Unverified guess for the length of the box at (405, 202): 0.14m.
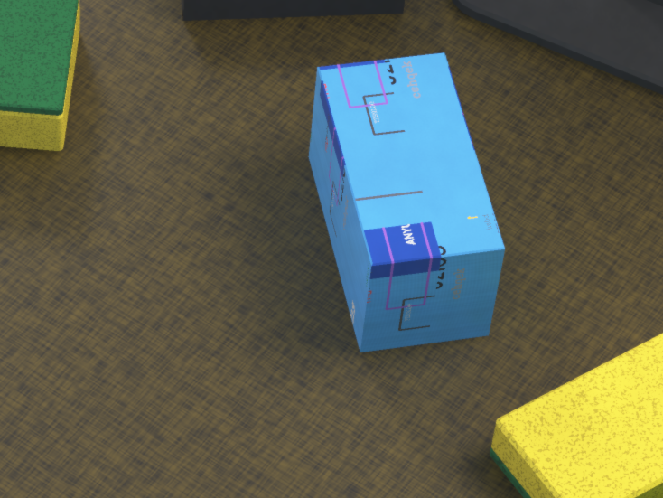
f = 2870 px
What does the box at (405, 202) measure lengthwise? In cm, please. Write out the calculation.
Distance ≈ 149.3 cm
Opposite edges: (369, 61), (443, 341)
Span in the image = sqrt((443 - 369)^2 + (341 - 61)^2) = 290 px
Physical span = distance * span in the image / focal length = 149.3 * 290 / 2870 = 15.1 cm
